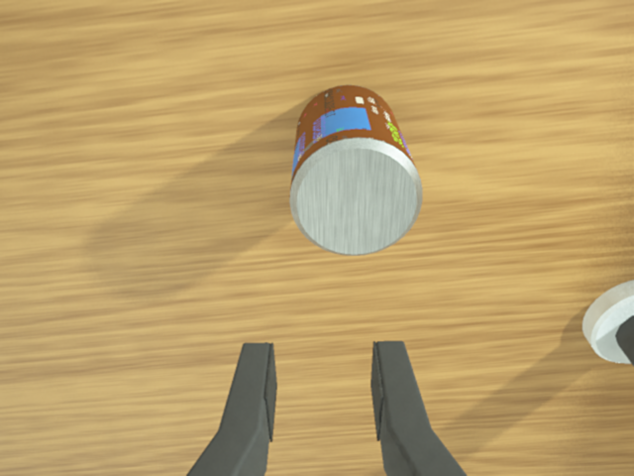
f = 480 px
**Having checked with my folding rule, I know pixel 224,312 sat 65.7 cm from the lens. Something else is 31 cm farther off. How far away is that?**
96.7 cm

